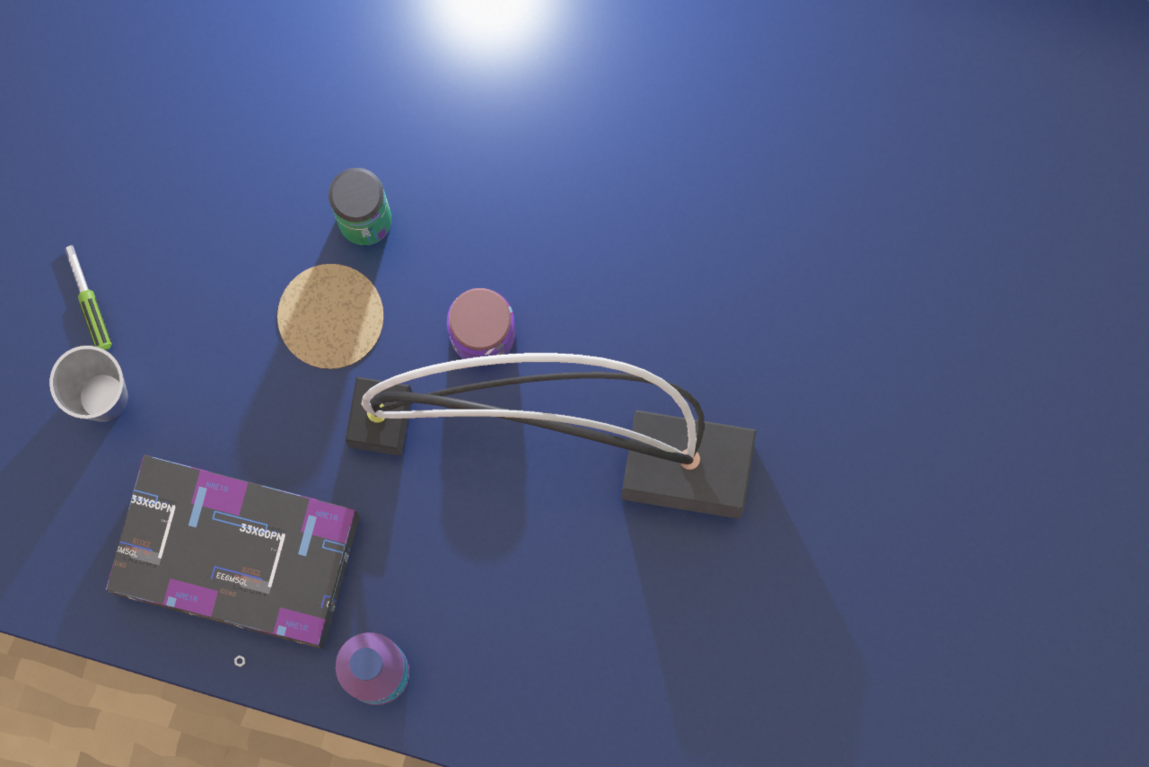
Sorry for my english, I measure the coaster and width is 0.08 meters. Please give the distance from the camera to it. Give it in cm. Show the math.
Physical span ≈ 8.0 cm (from the question)
Endpoints: (277, 316), (382, 316)
Apparent span = 382 − 277 = 105 px
Focal length ≈ 3280 px
Depth = focal length × physical span ÷ apparent span = 3280 × 8.0 ÷ 105 = 249.9 cm
